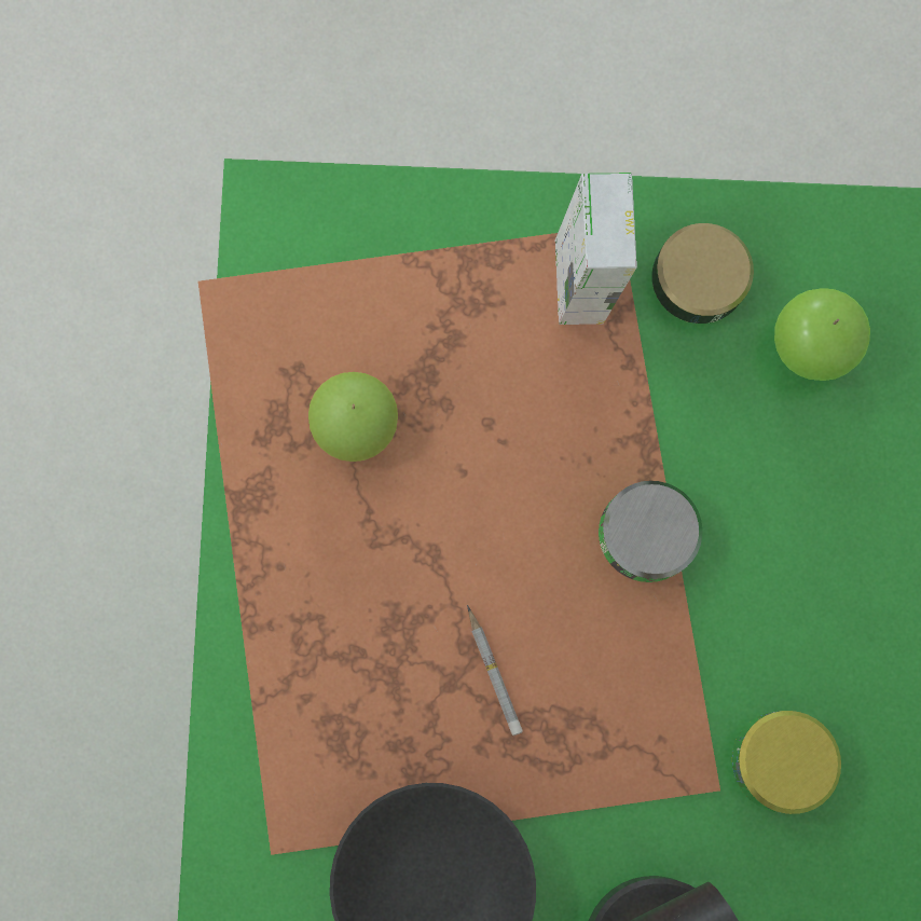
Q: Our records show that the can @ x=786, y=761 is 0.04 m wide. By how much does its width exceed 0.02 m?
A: 0.02 m
